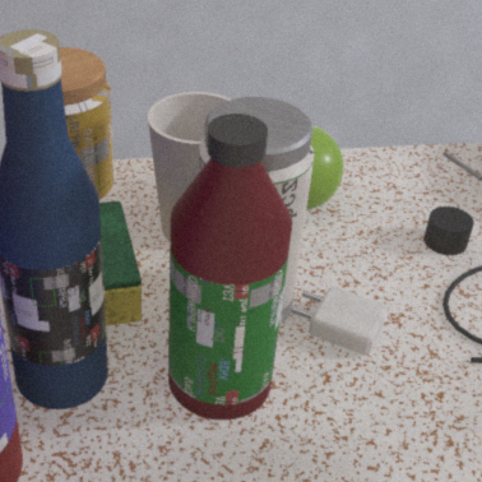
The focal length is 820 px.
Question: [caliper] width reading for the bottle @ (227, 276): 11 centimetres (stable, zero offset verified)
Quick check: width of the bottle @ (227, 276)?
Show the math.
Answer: Physical size ≈ 11.0 cm, as given
Answer: 11.0 cm
